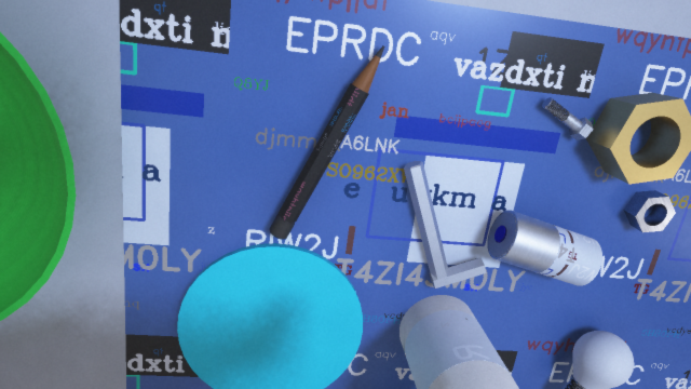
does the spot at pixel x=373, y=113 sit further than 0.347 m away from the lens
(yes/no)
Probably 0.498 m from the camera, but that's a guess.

No

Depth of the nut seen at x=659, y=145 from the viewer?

About 0.246 m

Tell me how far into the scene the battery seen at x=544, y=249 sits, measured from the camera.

About 0.24 m

